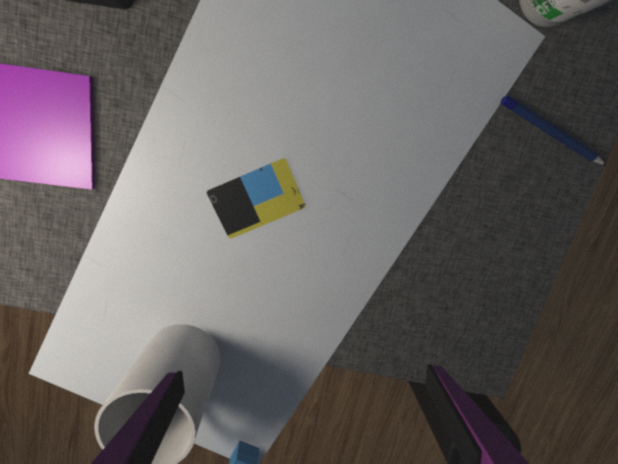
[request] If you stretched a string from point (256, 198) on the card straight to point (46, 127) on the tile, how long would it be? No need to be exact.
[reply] ~20 centimeters
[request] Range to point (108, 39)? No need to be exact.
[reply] ~31 centimeters
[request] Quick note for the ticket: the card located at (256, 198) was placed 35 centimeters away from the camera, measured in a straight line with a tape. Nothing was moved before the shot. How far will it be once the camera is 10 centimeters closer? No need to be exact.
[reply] 25 centimeters
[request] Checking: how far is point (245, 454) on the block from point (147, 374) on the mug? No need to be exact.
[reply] ~19 centimeters
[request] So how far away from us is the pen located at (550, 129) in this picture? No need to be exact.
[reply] ~34 centimeters
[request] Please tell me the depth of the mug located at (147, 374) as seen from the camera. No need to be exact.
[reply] ~30 centimeters
